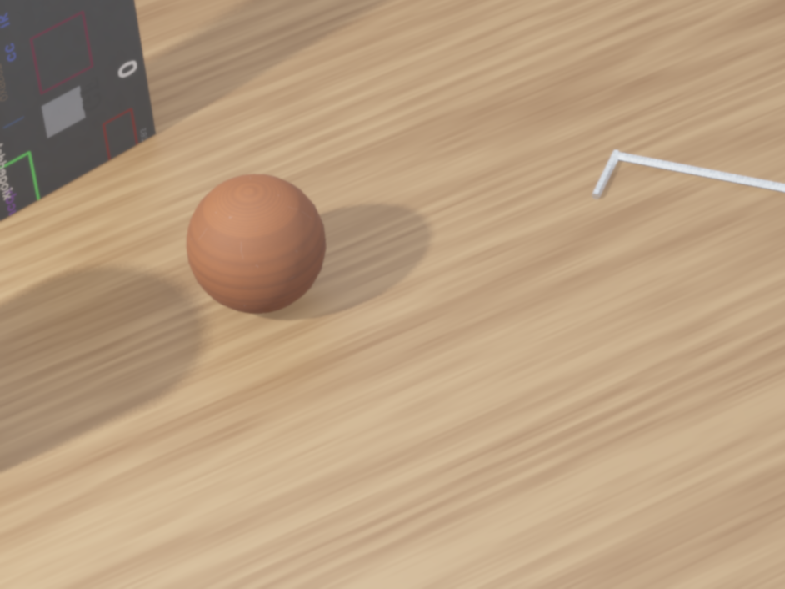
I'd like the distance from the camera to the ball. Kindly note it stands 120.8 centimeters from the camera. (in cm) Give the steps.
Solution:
Depth = 120.8 cm (as stated)
No estimate is needed, so the answer is 120.8 cm.
